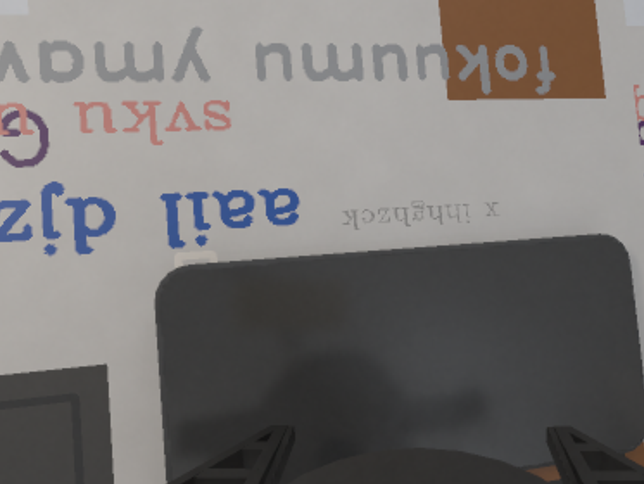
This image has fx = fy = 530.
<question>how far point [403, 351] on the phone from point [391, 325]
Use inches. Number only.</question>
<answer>0.3</answer>
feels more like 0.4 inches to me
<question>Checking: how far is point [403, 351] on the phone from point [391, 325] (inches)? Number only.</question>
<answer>0.3</answer>
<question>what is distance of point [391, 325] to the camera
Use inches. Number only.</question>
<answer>6.3</answer>
